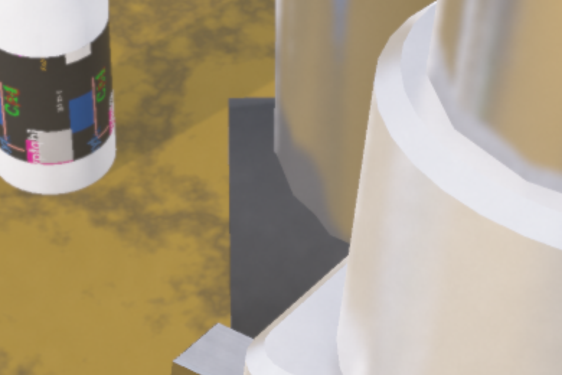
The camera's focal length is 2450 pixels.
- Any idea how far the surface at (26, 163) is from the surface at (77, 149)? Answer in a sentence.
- Between the surface at (26, 163) and the surface at (77, 149), the distance is 2 centimetres.
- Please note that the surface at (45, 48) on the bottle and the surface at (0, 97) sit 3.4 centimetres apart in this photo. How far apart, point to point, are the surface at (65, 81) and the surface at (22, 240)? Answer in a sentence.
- In the real scene, the surface at (65, 81) and the surface at (22, 240) are separated by 6.3 centimetres, point to point.
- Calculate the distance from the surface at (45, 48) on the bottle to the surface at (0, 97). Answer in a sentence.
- The segment joining the surface at (45, 48) on the bottle and the surface at (0, 97) has a length of 3.4 centimetres.
